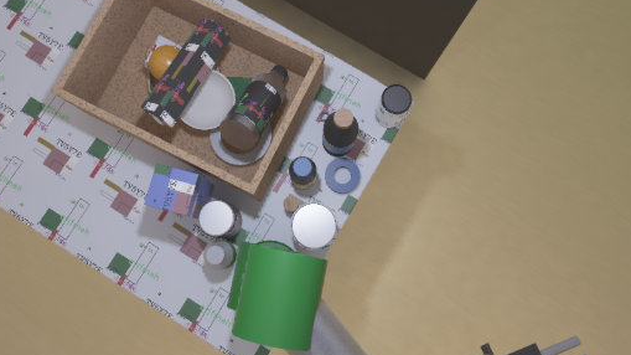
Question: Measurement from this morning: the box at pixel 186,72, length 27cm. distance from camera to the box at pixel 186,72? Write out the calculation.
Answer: Real size ≈ 27.0 cm (from the question)
Endpoints: (154, 119), (219, 22)
Size in the image = √((219 - 154)² + (119 - 22)²) = 117 px
Focal length ≈ 660 px
Depth = focal length × real size / size in the image = 660 × 27.0 / 117 = 152.3 cm
